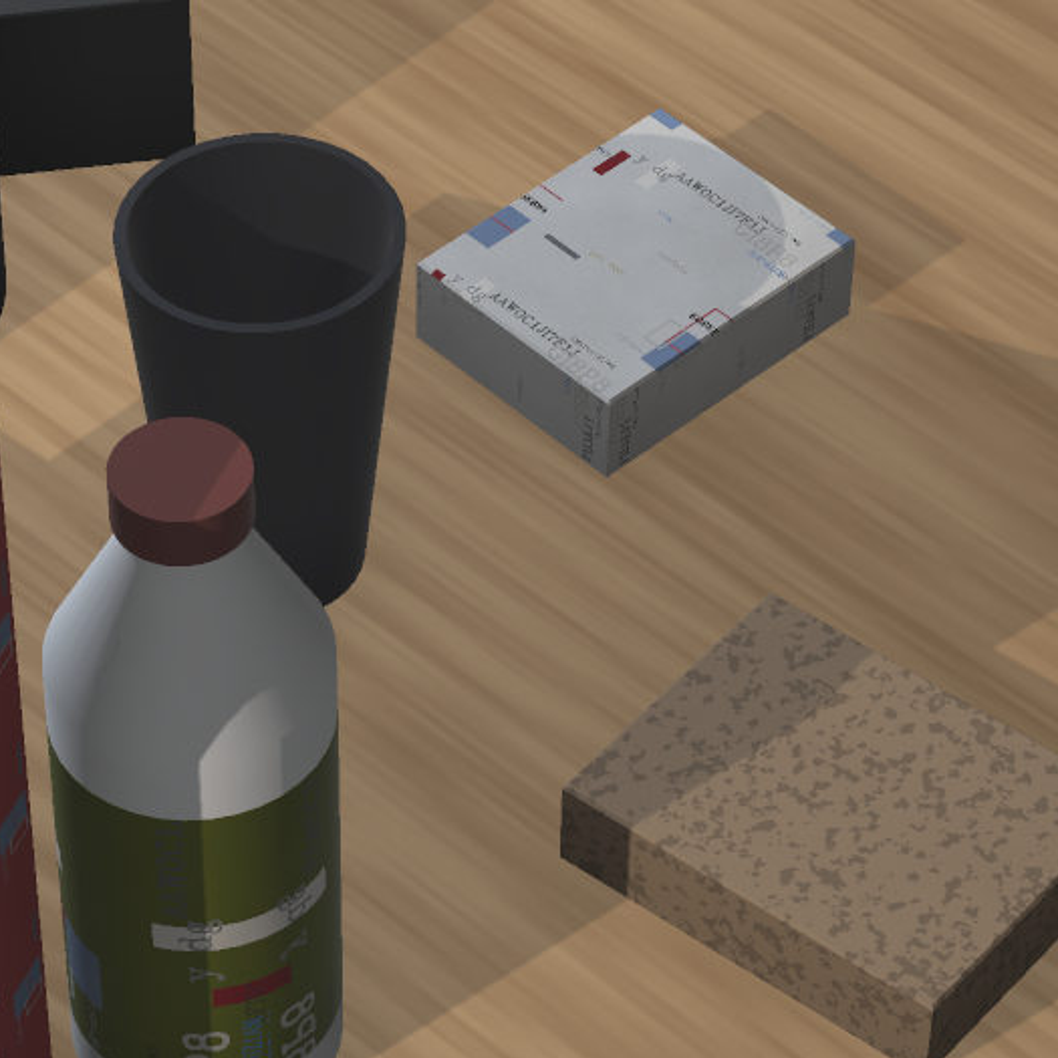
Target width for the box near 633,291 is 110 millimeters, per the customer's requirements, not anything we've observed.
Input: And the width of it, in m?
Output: 0.092 meters
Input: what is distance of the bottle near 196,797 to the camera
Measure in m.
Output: 1.046 meters
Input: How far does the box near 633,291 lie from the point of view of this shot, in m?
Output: 1.264 meters
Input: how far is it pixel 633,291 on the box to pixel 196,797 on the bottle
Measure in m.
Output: 0.28 meters
